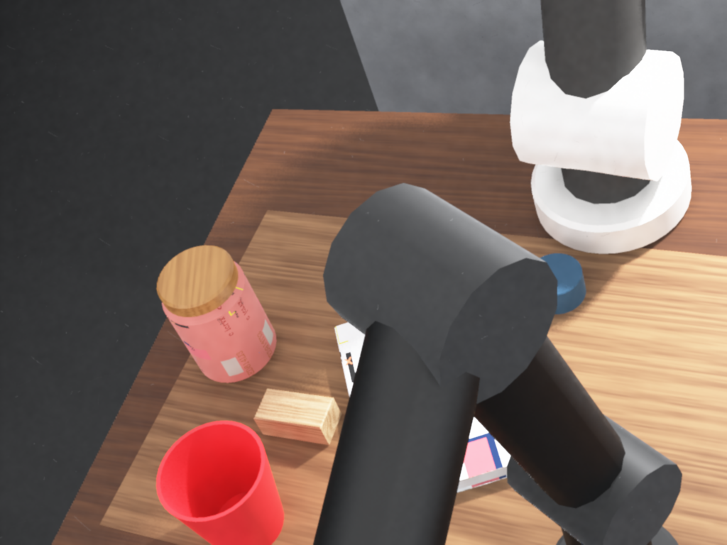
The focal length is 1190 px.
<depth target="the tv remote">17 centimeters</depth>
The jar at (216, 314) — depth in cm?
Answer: 94.6 centimeters
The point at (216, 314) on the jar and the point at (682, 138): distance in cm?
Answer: 44.3 centimeters
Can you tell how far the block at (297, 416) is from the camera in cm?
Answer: 94 centimeters
